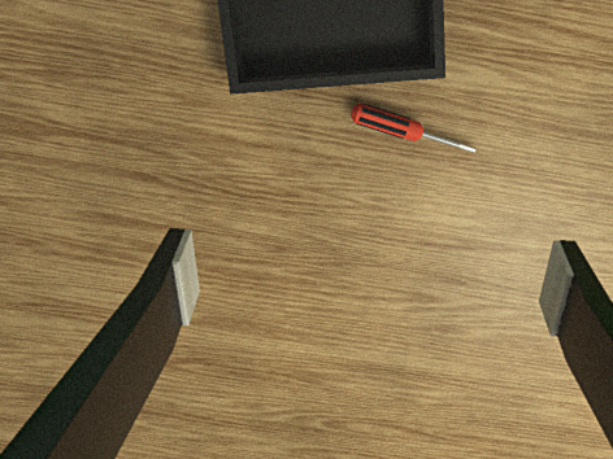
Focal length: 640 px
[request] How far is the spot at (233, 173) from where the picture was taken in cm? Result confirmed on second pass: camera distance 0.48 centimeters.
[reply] That 0.48 centimeters doesn't fit this picture. I'd estimate 40 centimeters.
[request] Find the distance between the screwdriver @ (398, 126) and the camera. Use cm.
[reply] 38 centimeters.
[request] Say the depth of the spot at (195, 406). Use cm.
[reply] 47 centimeters.
